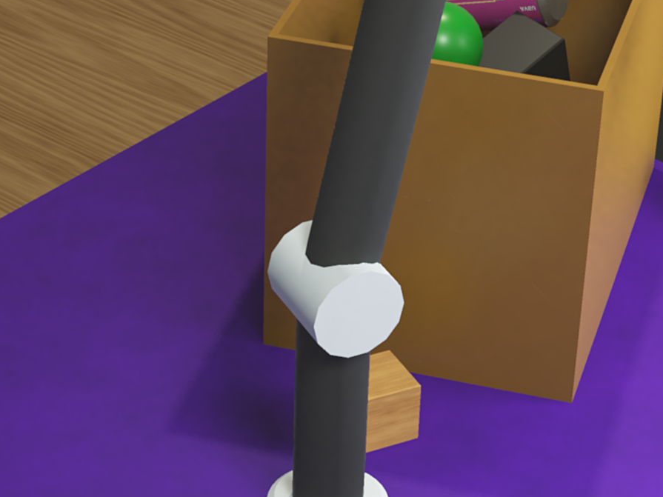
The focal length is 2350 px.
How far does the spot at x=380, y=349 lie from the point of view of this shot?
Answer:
1.5 meters.
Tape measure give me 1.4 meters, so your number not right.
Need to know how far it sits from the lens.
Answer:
1.4 meters.
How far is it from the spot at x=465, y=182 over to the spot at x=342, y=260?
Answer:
0.2 meters.
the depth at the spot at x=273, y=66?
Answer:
1.3 meters.
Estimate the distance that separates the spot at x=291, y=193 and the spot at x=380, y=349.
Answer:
0.1 meters.
